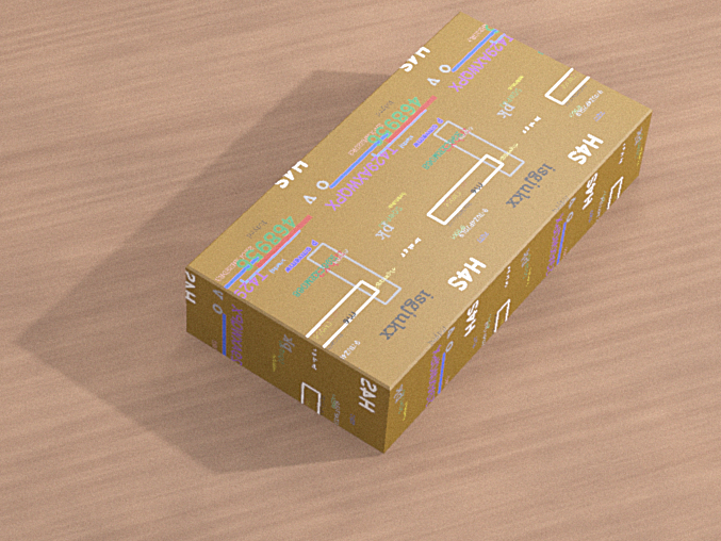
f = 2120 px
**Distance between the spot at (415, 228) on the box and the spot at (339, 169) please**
Around 4 centimeters.

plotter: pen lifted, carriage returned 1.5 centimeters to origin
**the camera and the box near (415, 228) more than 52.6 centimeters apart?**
Yes.

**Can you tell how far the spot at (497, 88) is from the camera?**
Around 82.9 centimeters.

